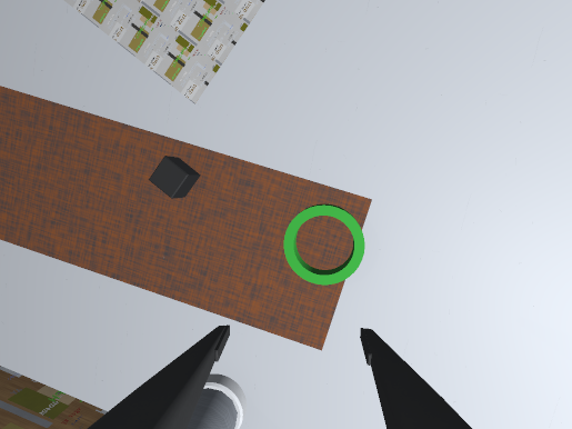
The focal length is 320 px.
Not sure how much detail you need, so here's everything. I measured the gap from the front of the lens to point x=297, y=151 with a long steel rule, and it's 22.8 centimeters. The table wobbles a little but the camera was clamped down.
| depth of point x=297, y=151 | 22.8 centimeters. |
